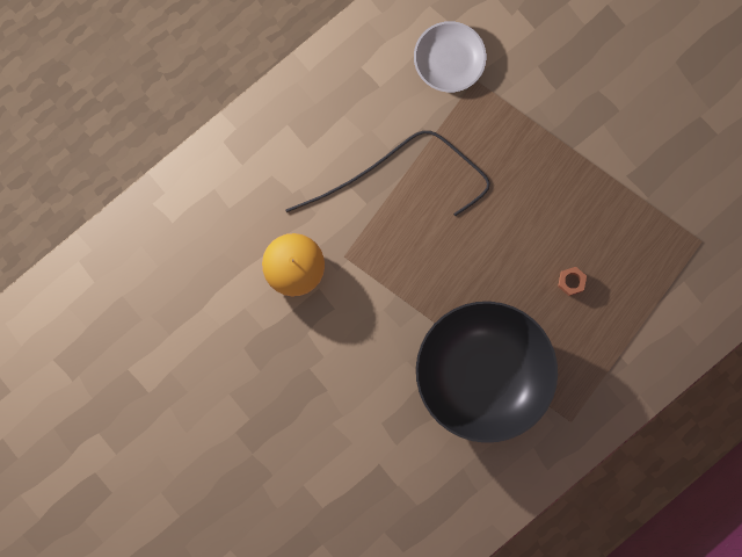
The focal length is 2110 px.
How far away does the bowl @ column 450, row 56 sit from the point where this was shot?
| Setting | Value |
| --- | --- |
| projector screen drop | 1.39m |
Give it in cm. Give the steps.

True size ~ 9.2 cm
Opposite edges: (424, 31), (474, 81)
Apparent size = sqrt((474 - 424)**2 + (81 - 31)**2) = 71 px
Distance = focal length * true size / apparent size = 2110 * 9.2 / 71 = 273.4 cm
